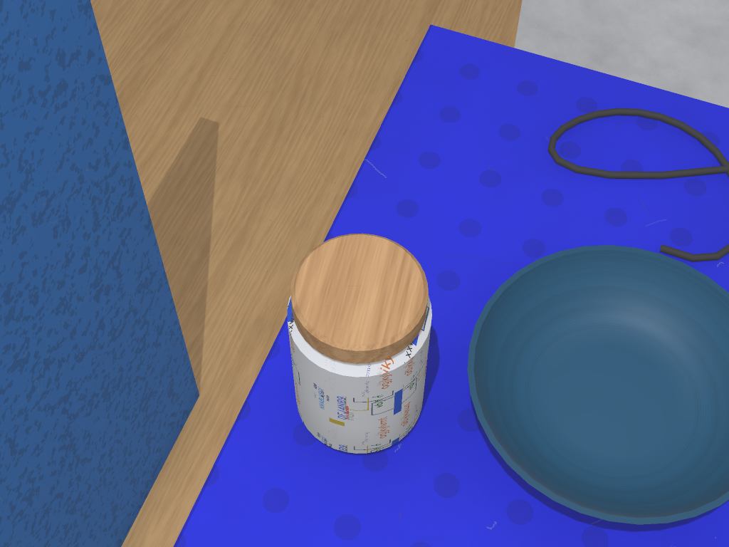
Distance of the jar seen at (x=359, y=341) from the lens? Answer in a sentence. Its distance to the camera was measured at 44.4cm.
The depth is 44.4cm.
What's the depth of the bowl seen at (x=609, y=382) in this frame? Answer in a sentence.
It's 54.7cm away.
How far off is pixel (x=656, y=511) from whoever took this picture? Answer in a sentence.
The camera is 49.4cm from pixel (x=656, y=511).
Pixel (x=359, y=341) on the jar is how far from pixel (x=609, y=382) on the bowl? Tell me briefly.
Straight line: 16.3cm.
